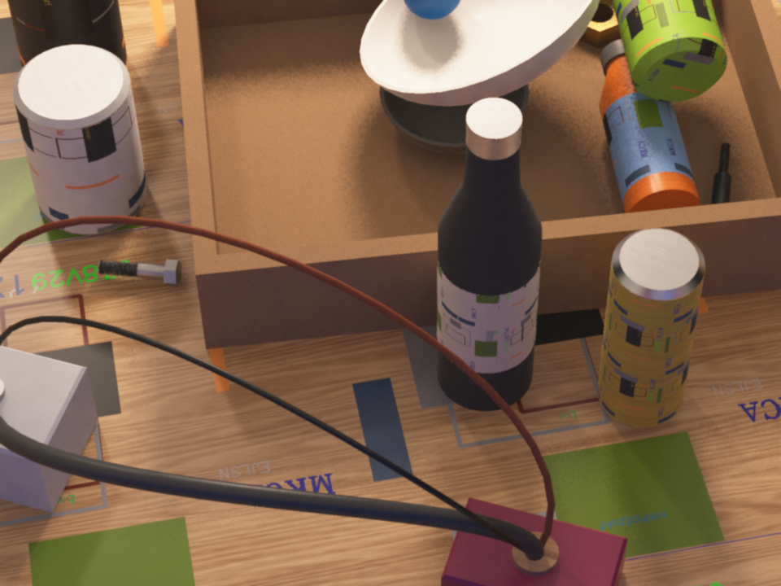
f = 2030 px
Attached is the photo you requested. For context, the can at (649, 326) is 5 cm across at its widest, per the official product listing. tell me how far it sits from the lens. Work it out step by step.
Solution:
Real span ≈ 5.0 cm (given)
Endpoints: (605, 320), (693, 335)
Span in the image = √((693 - 605)² + (335 - 320)²) = 89 px
Depth = focal length · real span / span in the image = 2030 · 5.0 / 89 = 114.0 cm
